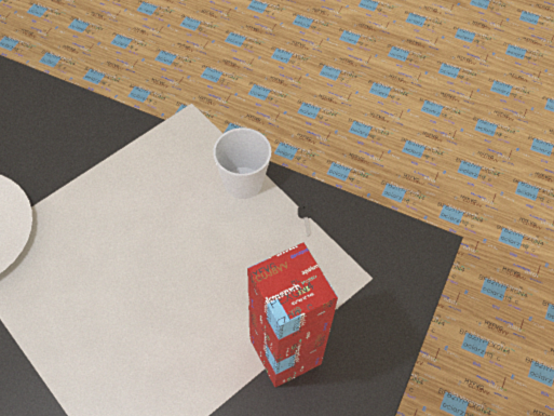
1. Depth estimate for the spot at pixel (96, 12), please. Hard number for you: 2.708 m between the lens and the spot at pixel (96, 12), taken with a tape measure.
2.708 m
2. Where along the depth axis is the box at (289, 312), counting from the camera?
0.878 m
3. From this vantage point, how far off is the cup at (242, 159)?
1.307 m
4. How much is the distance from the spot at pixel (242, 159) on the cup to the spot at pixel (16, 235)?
0.441 m
